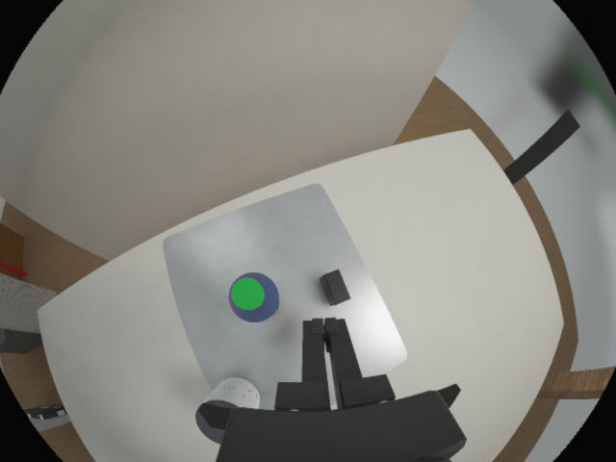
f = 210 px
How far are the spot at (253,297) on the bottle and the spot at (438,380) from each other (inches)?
roughly 16.8 inches
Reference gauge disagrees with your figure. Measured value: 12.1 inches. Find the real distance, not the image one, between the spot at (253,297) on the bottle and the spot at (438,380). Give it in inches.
12.1 inches, going by the figure you gave.
